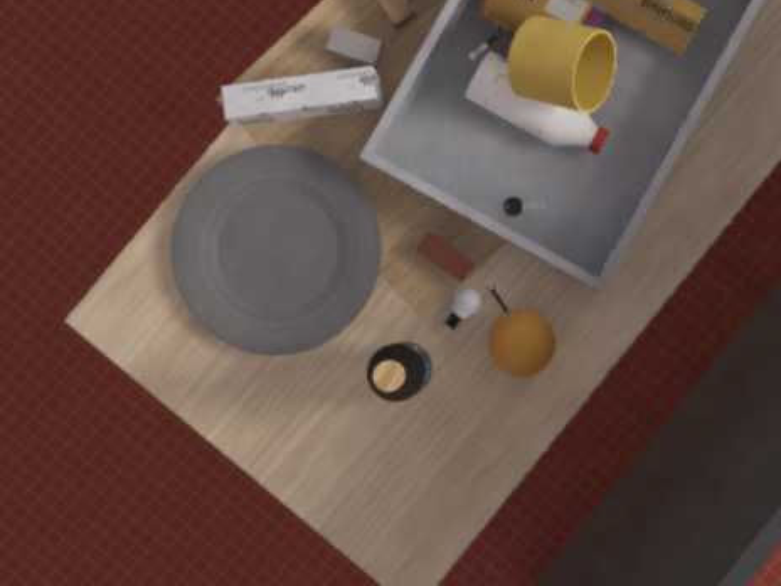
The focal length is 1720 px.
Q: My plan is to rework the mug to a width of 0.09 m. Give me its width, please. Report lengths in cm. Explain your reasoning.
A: Distance from the camera: about 179.6 cm
Endpoints: (551, 102), (571, 24)
Size in the image = sqrt((571 - 551)^2 + (102 - 24)^2) = 81 px
Real size = distance from the camera * size in the image / focal length = 179.6 * 81 / 1720 = 8.5 cm
